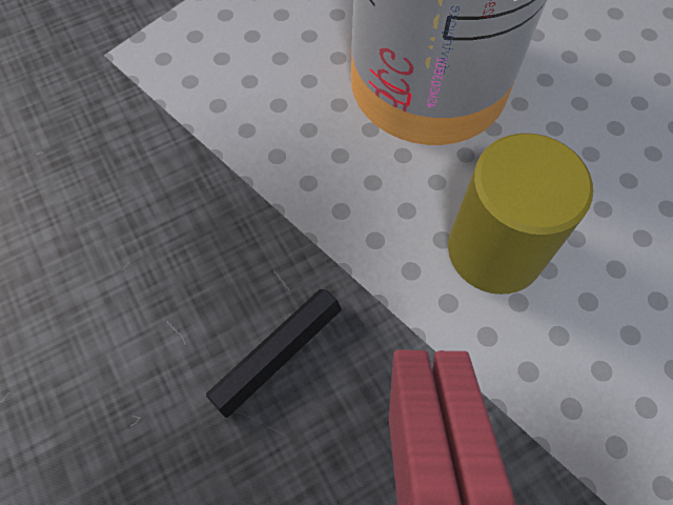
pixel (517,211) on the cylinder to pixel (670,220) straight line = 3.1 inches
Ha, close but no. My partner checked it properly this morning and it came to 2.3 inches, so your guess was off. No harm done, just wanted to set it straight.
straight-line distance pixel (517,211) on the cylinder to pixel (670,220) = 2.3 inches
